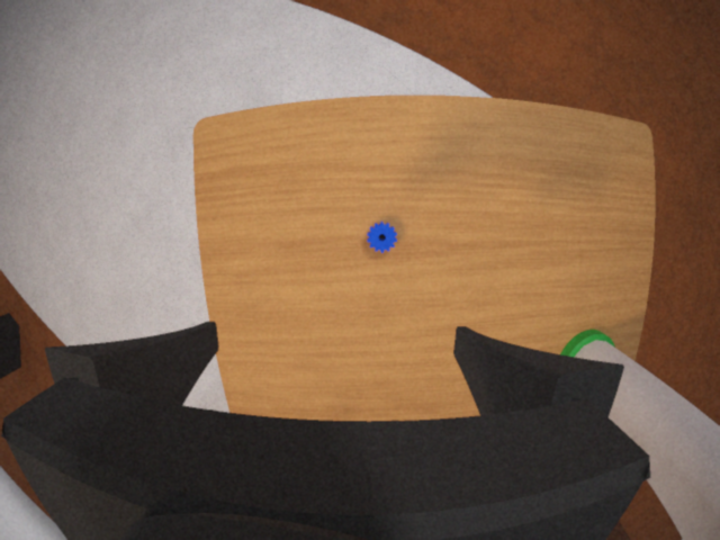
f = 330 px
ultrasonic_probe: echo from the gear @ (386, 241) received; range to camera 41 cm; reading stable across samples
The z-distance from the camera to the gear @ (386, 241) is 41 cm.
